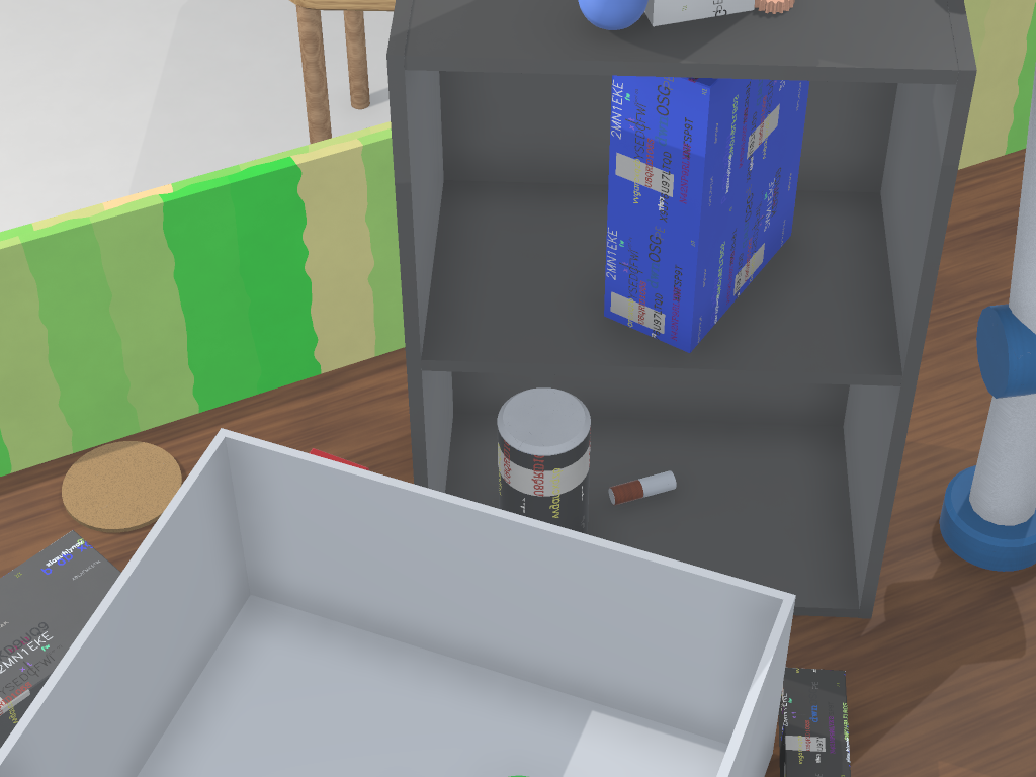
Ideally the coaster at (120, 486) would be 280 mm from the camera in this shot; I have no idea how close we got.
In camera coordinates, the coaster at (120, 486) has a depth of 1517 mm.
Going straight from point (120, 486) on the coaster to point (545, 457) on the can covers 357 mm.
